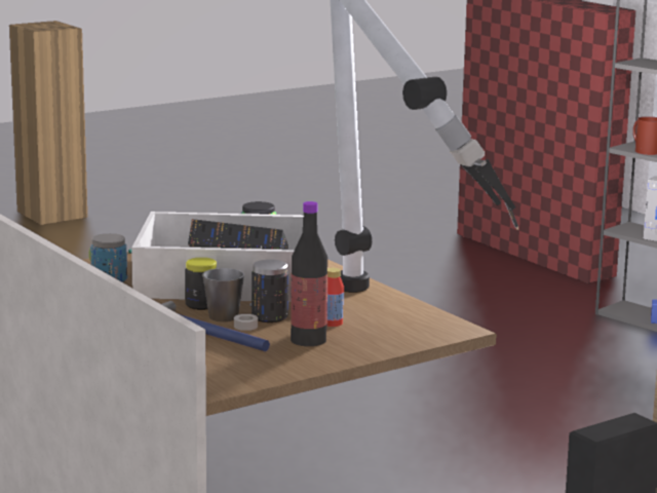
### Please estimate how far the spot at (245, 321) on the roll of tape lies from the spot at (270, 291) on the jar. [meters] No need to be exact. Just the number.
0.1

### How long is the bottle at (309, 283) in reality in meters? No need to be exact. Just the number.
0.3

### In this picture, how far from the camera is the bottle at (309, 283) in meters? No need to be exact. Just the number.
3.3

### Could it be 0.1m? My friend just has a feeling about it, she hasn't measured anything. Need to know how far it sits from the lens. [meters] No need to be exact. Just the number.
3.3

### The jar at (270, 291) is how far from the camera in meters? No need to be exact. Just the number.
3.4

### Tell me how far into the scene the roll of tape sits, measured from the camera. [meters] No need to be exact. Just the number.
3.4

